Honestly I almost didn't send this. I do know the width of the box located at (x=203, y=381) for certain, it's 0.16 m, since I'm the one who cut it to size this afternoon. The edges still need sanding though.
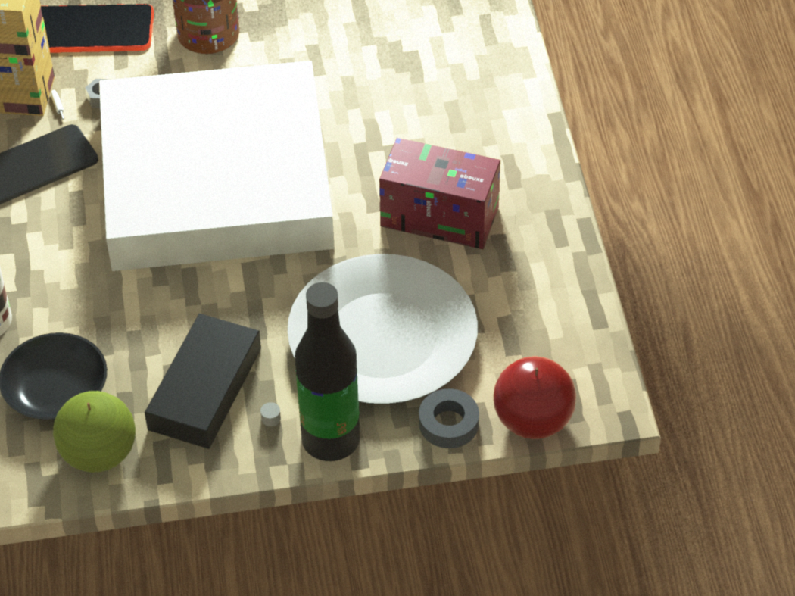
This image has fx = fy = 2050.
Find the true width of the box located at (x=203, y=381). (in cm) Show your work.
Real size = 16.0 cm (from the question)
There's nothing to calculate: the width is 16.0 cm.
